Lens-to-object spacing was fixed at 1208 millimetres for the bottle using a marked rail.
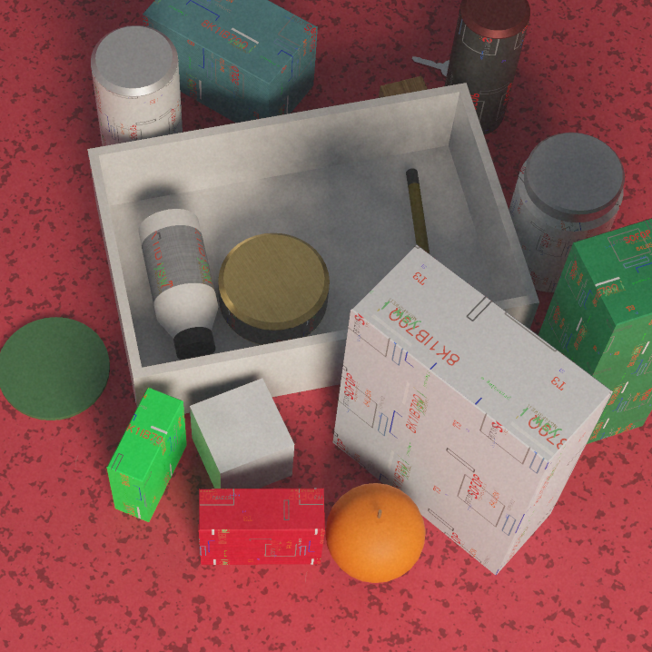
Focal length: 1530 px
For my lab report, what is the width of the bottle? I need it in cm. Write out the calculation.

Depth = 120.8 cm (given)
Endpoints: (151, 290), (211, 277)
Size in pixels = sqrt((211 - 151)**2 + (290 - 277)**2) = 61 px
Actual size = depth * size in pixels / focal length = 120.8 * 61 / 1530 = 4.8 cm
